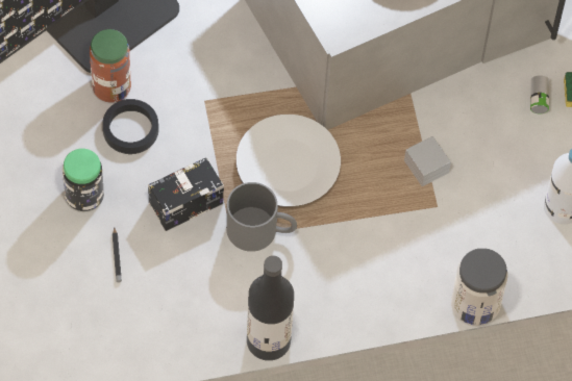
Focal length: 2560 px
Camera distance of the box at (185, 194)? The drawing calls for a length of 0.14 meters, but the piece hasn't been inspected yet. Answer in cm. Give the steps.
Physical size ≈ 12.7 cm
Edges: (153, 209), (219, 178)
Size in the image = √((219 − 153)² + (209 − 178)²) = 73 px
Distance from the camera = focal length × physical size ÷ size in the image = 2560 × 12.7 ÷ 73 = 445.4 cm
